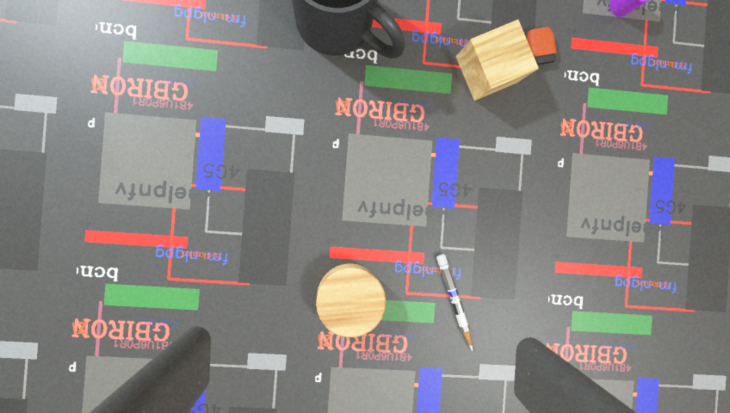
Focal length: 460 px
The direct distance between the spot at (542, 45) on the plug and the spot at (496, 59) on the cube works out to 6.8 cm.
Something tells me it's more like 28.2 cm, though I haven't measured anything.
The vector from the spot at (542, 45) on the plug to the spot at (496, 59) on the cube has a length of 6.8 cm.
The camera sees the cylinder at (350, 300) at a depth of 37.8 cm.
